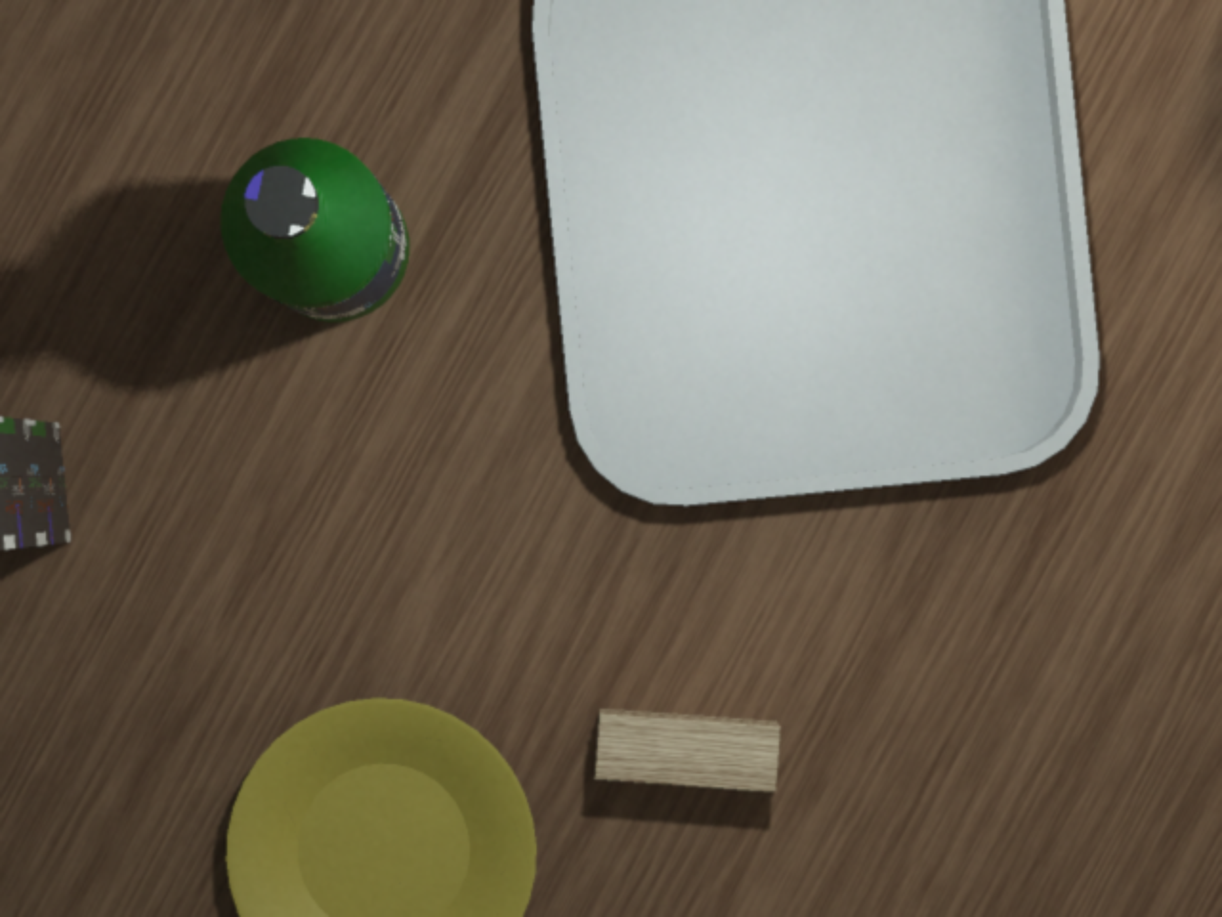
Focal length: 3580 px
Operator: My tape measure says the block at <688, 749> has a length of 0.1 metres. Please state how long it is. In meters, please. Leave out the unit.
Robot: 0.1
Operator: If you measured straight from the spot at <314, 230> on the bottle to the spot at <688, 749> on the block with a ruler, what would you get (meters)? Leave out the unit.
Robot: 0.41
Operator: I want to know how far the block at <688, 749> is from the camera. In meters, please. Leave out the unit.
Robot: 1.99
